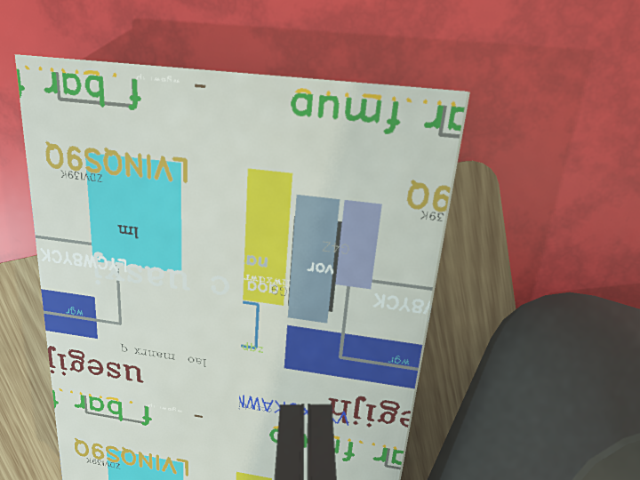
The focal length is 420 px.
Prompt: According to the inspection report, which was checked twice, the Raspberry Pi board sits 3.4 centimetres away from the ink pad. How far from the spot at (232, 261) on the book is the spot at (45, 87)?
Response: 9.8 centimetres

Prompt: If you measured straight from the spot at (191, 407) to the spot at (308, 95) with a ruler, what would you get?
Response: 14.8 centimetres

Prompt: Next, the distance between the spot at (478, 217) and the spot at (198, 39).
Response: 13.9 centimetres

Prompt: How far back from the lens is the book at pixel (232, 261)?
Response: 17.2 centimetres

